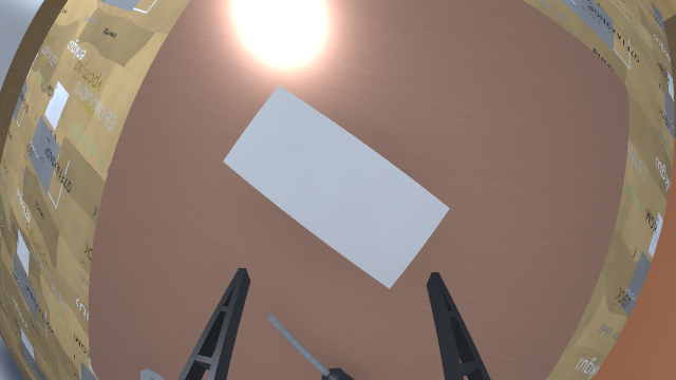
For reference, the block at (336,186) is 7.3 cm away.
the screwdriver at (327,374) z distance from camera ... 9.7 cm
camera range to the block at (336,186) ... 7.3 cm
